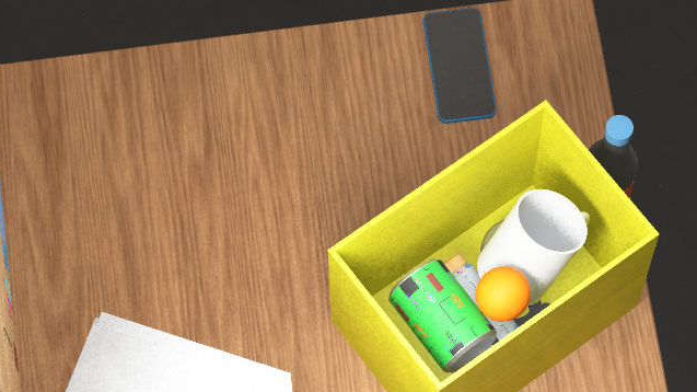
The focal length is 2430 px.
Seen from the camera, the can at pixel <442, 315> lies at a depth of 267cm.
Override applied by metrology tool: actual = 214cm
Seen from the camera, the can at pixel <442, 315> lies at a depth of 214cm.
